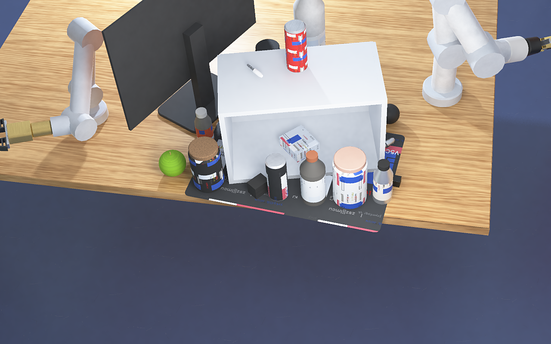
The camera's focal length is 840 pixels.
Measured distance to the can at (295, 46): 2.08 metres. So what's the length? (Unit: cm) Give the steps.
Distance from the camera = 208.0 cm (your figure)
Edge pixels: (294, 19), (297, 72)
Apparent size = sqrt((297 - 294)^2 + (72 - 19)^2) = 53 px
Real size = distance from the camera * apparent size / focal length = 208.0 * 53 / 840 = 13.1 cm
